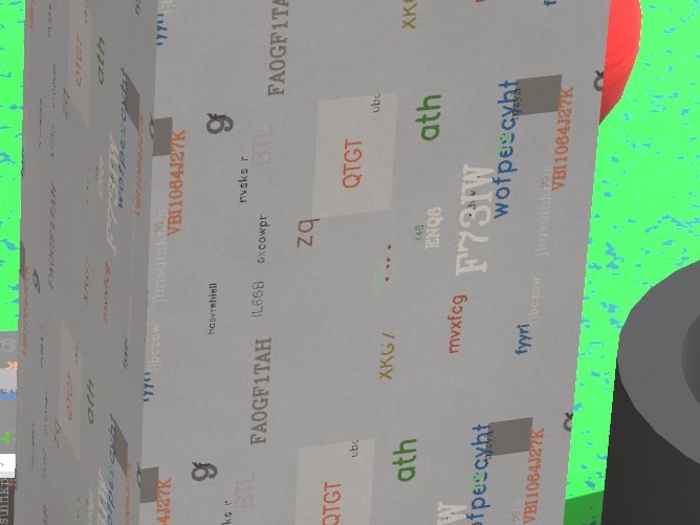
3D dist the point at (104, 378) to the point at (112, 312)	1.4 cm
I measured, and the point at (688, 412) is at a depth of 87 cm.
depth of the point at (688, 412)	87 cm
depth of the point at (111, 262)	74.9 cm
